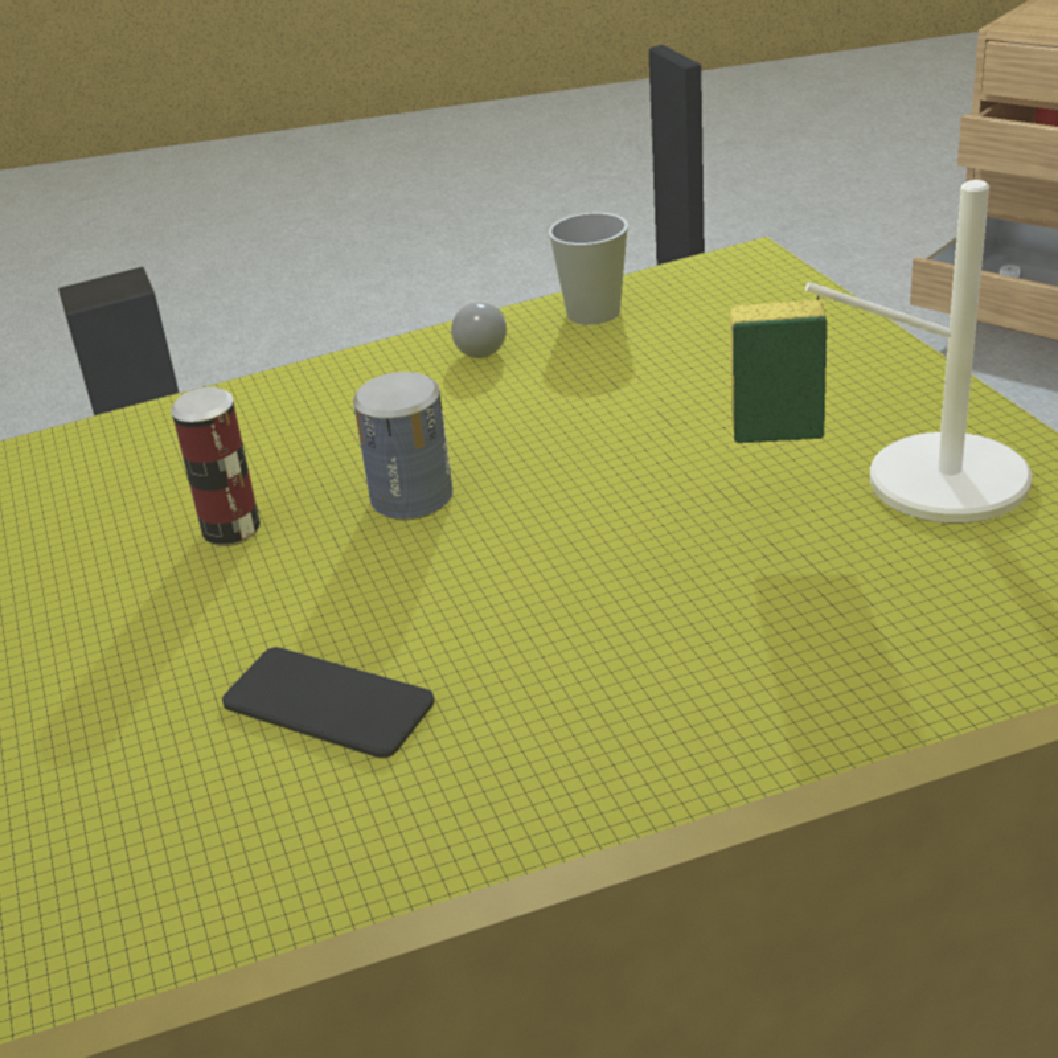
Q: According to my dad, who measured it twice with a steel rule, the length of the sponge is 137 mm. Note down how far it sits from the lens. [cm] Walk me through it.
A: Real span ~ 13.7 cm (given)
Endpoints: (778, 304), (780, 441)
Span in pixels = sqrt((780 - 778)**2 + (441 - 304)**2) = 137 px
Focal length ~ 1460 px
Distance from the camera = focal length * real span / span in pixels = 1460 * 13.7 / 137 = 146.0 cm
